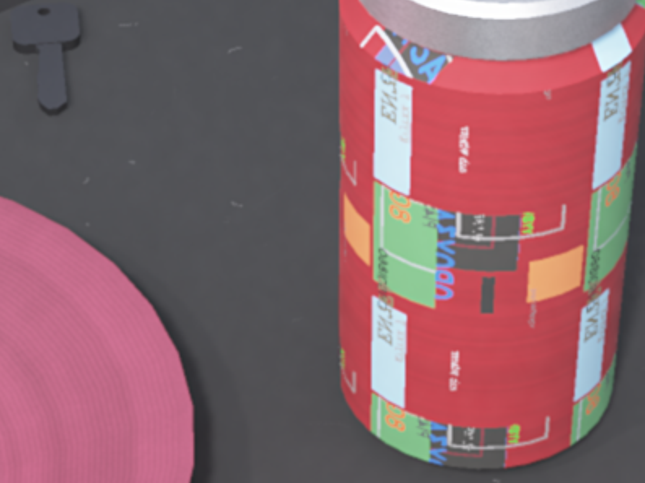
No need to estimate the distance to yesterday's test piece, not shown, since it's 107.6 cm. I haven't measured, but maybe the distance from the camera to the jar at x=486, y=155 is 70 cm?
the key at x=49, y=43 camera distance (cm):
73.6
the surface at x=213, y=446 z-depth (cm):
61.1
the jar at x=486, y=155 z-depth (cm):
53.3
